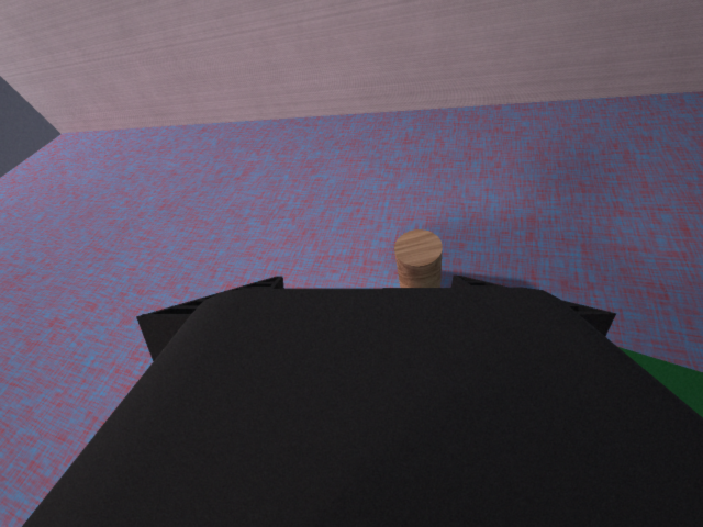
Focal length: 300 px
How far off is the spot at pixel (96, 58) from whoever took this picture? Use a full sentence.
The spot at pixel (96, 58) has a depth from the camera of 65.6 cm.
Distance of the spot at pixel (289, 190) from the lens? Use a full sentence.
The camera sees the spot at pixel (289, 190) at a depth of 48.4 cm.
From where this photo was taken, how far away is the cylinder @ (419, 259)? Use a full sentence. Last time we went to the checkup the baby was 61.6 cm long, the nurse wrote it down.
Relative to the camera, the cylinder @ (419, 259) sits at a depth of 26.8 cm.
